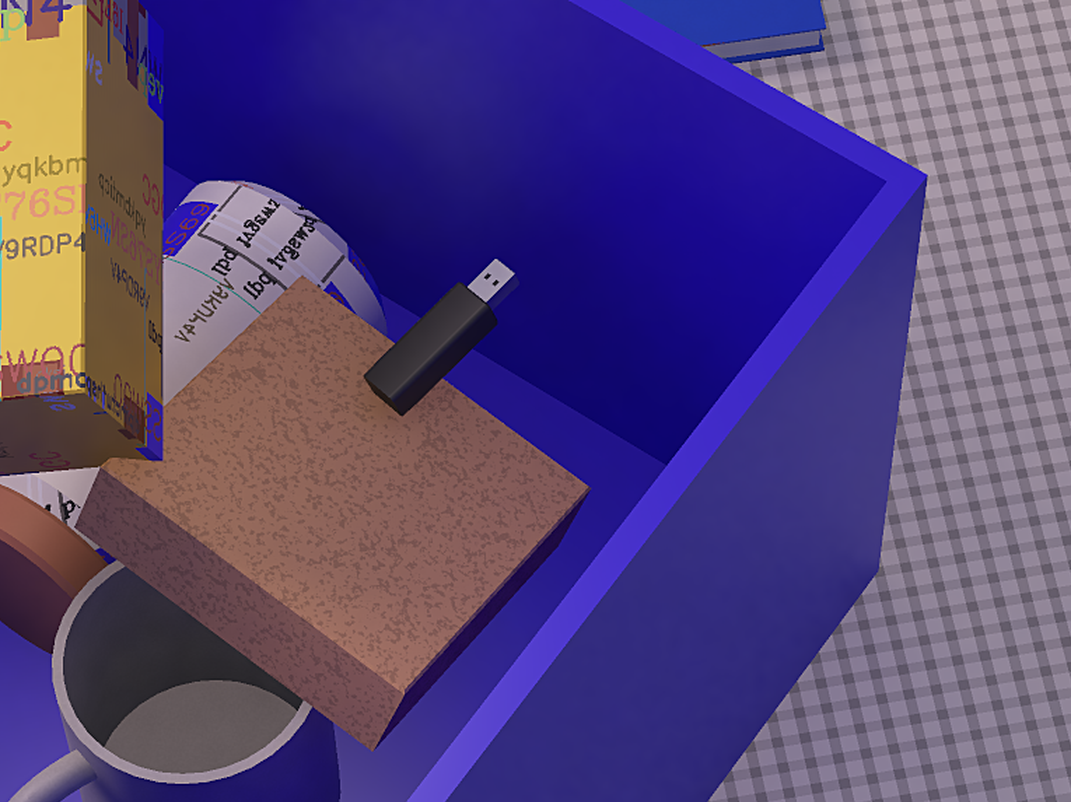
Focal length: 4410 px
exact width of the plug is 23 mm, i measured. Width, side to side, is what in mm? 23 mm
